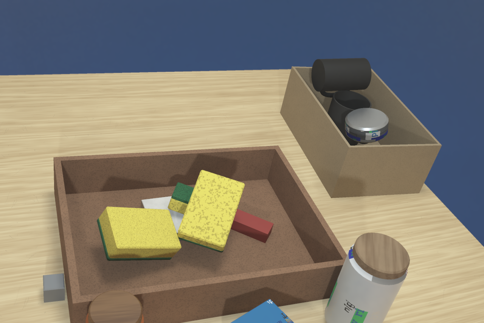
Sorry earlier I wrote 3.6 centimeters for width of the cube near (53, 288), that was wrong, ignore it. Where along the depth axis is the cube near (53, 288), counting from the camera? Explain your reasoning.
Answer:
True size ~ 2.7 cm
Opposite edges: (43, 288), (64, 287)
Size in the image = sqrt((64 - 43)**2 + (288 - 287)**2) = 21 px
Focal length ~ 570 px
Depth = focal length * true size / size in the image = 570 * 2.7 / 21 = 73.3 cm
